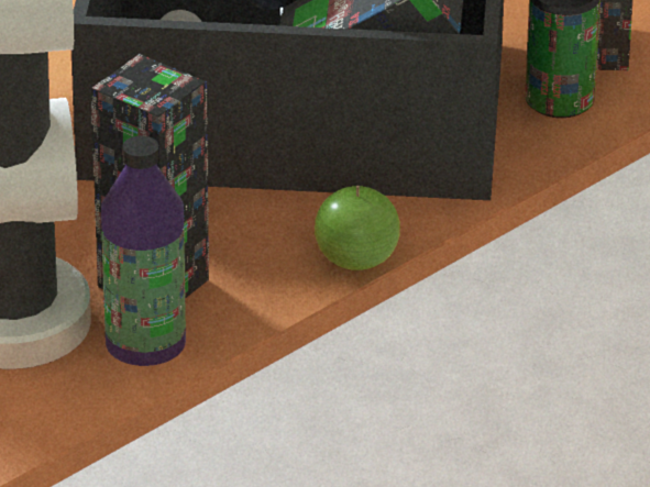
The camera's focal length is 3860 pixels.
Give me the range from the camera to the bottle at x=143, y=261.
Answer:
Measured from the camera, the bottle at x=143, y=261 is 3.24 meters away.
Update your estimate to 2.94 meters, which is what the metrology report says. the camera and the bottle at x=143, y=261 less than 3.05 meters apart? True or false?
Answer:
True
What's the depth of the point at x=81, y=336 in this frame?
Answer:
Seen from the camera, the point at x=81, y=336 lies at a depth of 3.02 meters.
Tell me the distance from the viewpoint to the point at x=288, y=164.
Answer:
The distance between the lens and the point at x=288, y=164 is 3.18 meters.
